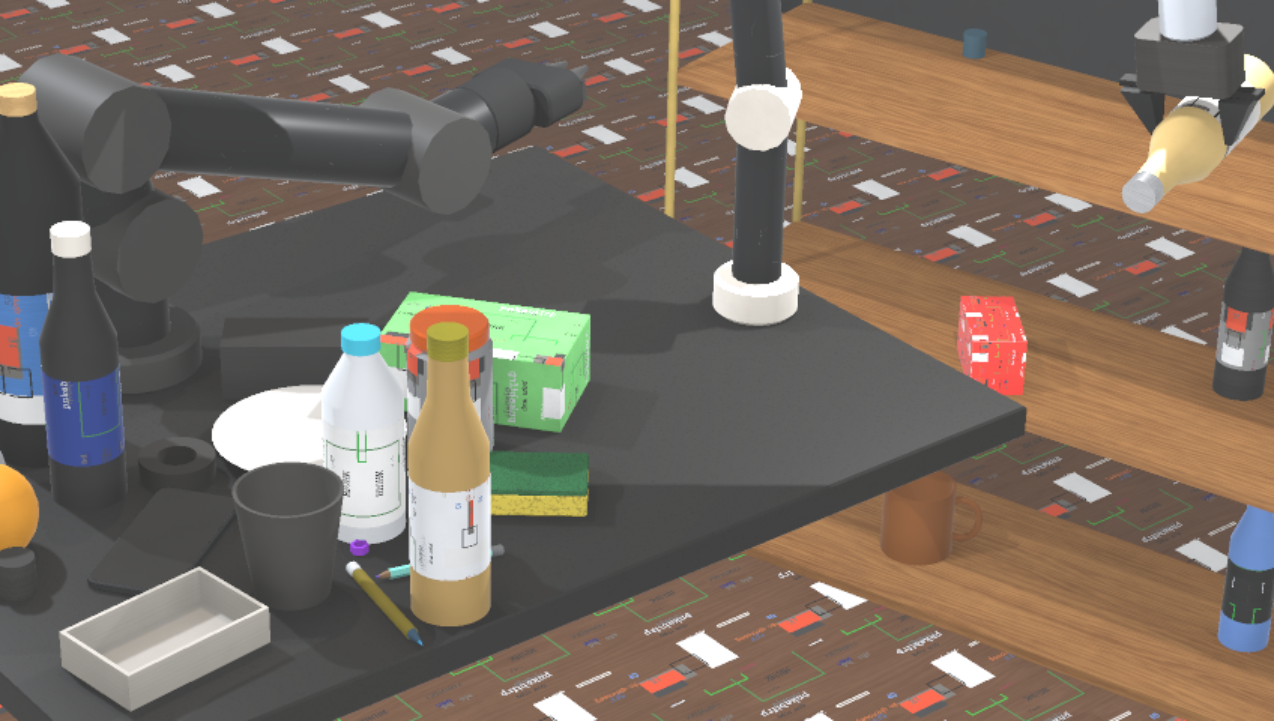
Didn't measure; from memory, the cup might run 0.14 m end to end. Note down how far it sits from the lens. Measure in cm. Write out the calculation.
Real span ≈ 11.0 cm
Endpoints: (273, 607), (291, 462)
Span in the image = √((291 - 273)² + (607 - 462)²) = 146 px
Focal length ≈ 2990 px
Distance = focal length · real span / span in the image = 2990 · 11.0 / 146 = 225.3 cm
